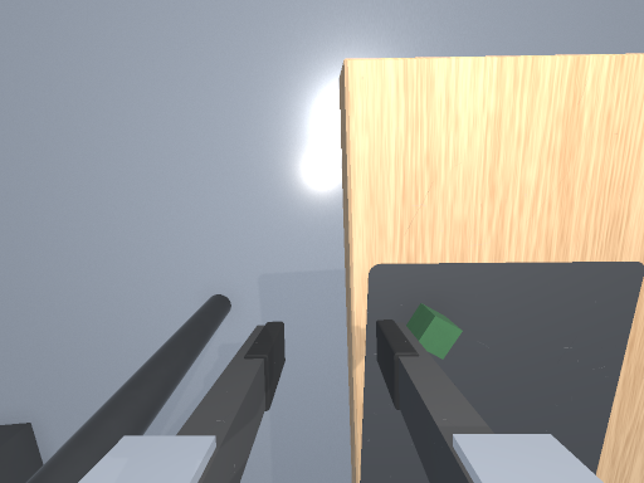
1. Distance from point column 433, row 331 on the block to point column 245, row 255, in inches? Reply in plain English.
Between point column 433, row 331 on the block and point column 245, row 255, the distance is 31.9 inches.
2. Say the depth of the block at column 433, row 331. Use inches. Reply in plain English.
The block at column 433, row 331 sits 6.3 inches from the camera.
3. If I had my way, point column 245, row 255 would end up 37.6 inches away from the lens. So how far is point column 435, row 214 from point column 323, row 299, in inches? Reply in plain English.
Taking depth into account, point column 435, row 214 and point column 323, row 299 are 31.8 inches apart.
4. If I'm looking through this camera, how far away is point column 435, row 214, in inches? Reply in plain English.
Measured from the camera, point column 435, row 214 is 6.7 inches away.
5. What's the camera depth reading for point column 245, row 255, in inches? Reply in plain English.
The depth of point column 245, row 255 is 35 inches.
